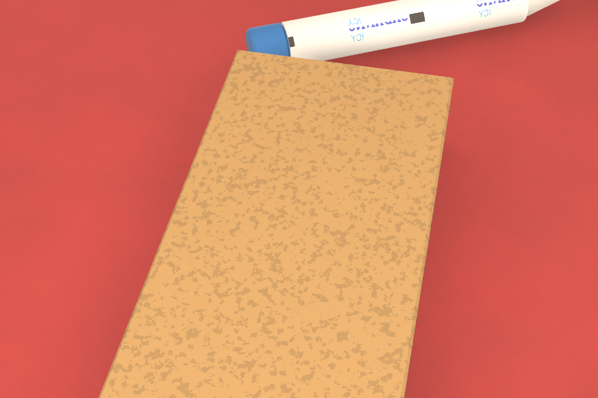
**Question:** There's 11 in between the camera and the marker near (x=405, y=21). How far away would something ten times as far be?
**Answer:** It works out to 110 in.

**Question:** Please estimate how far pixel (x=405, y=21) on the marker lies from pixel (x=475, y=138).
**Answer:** Straight line: 1.7 in.

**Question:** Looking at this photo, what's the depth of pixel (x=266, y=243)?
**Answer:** 8.1 in from the camera.

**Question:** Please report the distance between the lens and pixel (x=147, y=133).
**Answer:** Depth: 10.5 in.

